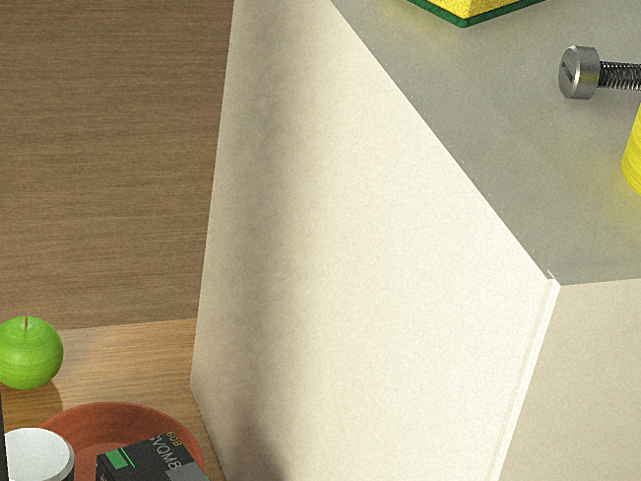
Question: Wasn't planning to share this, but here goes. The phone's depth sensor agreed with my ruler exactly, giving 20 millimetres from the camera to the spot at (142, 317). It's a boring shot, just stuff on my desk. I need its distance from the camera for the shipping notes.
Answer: That 20 millimetres doesn't fit this picture. I'd estimate 2525 millimetres.

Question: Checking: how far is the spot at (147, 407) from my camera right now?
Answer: 1144 millimetres

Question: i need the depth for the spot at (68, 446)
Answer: 951 millimetres

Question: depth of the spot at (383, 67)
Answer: 736 millimetres

